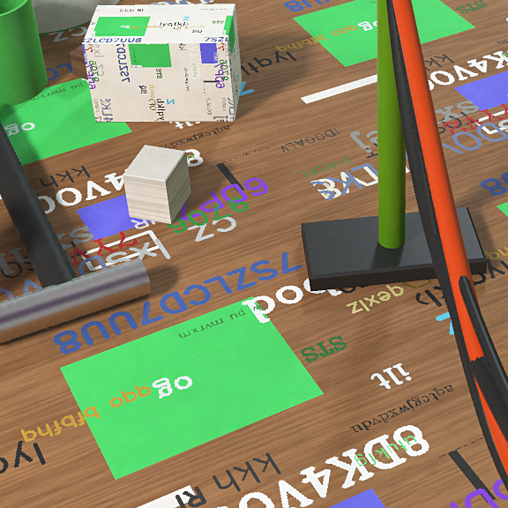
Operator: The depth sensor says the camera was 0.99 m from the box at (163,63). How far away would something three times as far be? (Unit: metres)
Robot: 2.97 m.
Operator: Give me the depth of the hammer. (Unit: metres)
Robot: About 0.853 m.
